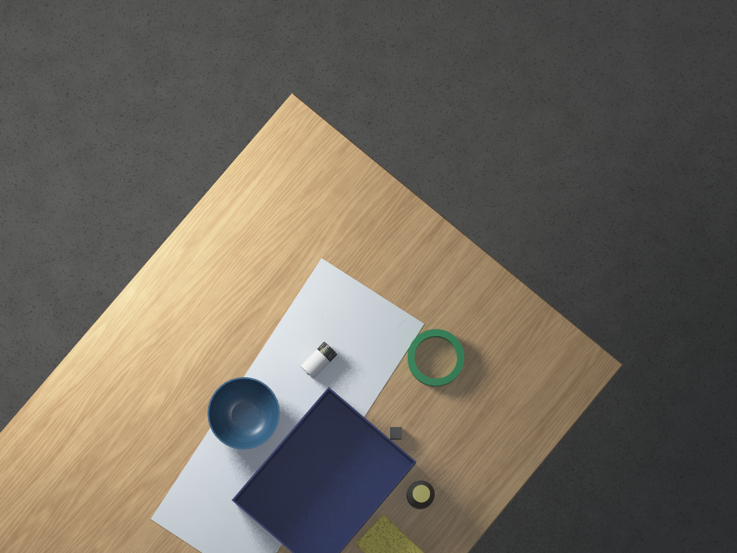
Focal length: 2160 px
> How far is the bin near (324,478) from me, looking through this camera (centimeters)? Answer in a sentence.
The camera sees the bin near (324,478) at a depth of 381 centimetres.
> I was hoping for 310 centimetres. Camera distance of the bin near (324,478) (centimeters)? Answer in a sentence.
Measured from the camera, the bin near (324,478) is 381 centimetres away.
